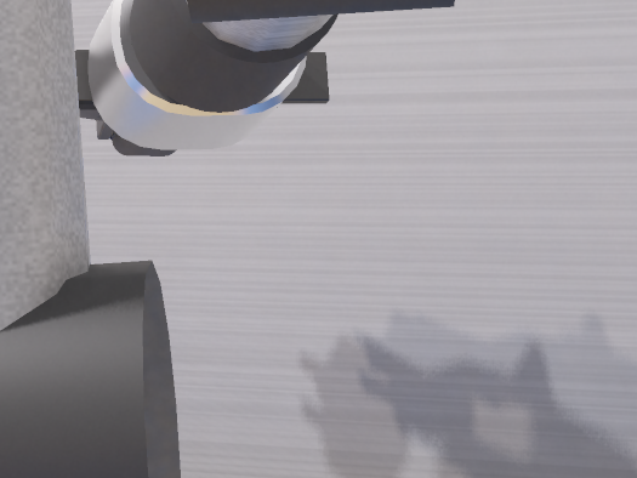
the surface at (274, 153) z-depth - 37.7 in
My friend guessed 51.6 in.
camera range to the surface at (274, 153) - 37.7 in
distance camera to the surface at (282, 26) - 25 in
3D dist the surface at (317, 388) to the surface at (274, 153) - 4.4 in
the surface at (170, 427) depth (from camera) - 15.8 in
